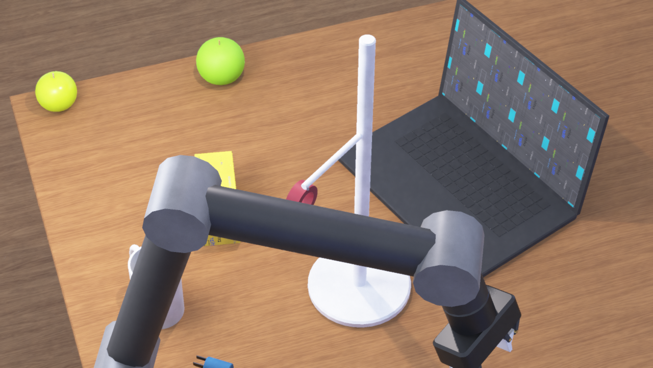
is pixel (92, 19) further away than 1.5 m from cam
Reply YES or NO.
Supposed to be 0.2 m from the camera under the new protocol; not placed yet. YES
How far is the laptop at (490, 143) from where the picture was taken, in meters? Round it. about 2.5 m
